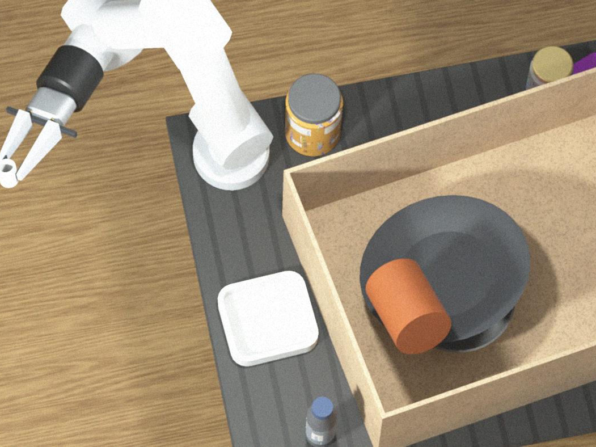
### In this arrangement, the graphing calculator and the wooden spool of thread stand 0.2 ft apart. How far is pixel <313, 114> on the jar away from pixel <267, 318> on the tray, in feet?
1 ft or so.

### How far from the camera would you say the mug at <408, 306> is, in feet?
About 13.2 ft from the camera.

